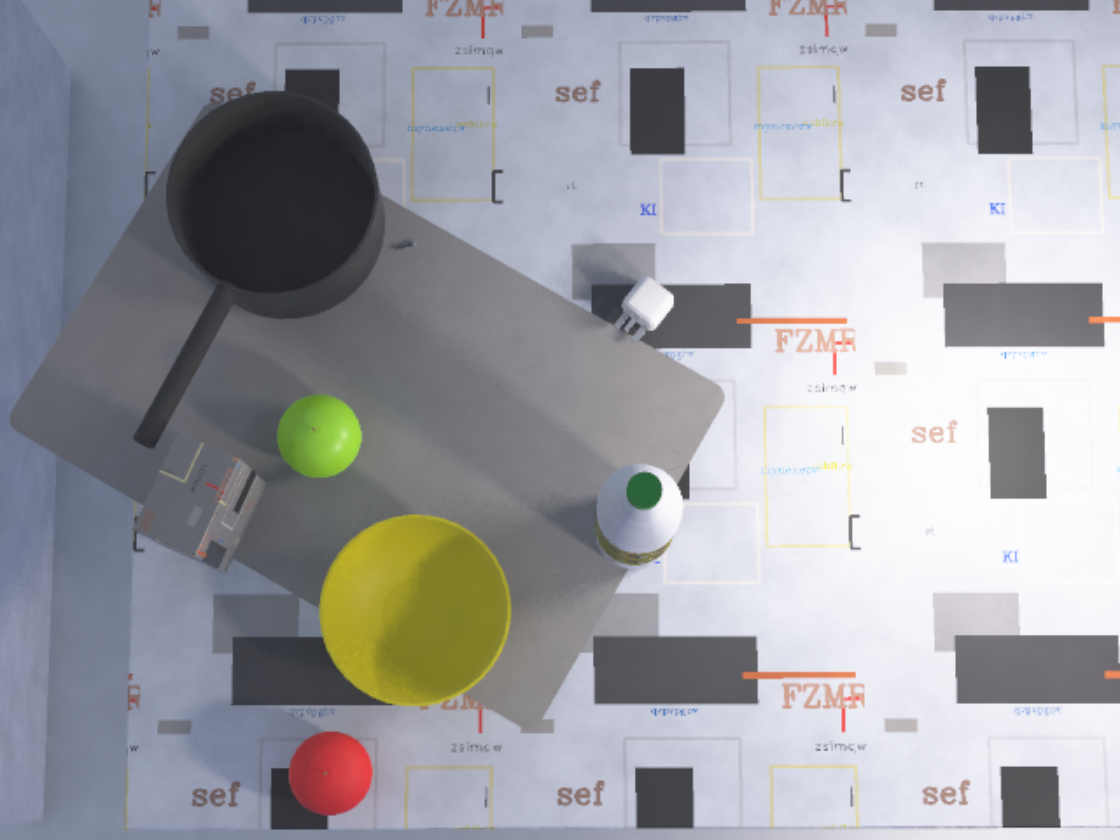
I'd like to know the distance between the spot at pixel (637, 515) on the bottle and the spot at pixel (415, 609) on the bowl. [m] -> 0.33 m
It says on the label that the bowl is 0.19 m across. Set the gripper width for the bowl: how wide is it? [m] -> 0.19 m
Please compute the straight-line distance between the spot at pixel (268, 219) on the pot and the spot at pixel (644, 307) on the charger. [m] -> 0.41 m
